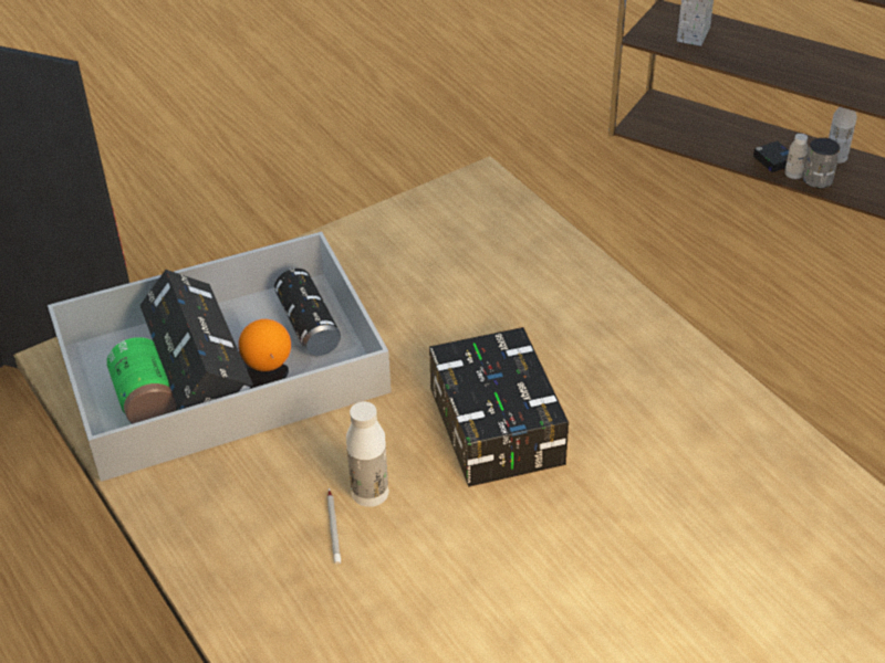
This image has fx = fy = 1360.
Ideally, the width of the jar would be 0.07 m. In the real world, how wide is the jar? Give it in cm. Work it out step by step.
Distance ≈ 169.5 cm
Opposite edges: (114, 388), (163, 371)
Apparent span = √((163 − 114)² + (388 − 371)²) = 52 px
True span = distance × apparent span ÷ focal length = 169.5 × 52 ÷ 1360 = 6.5 cm
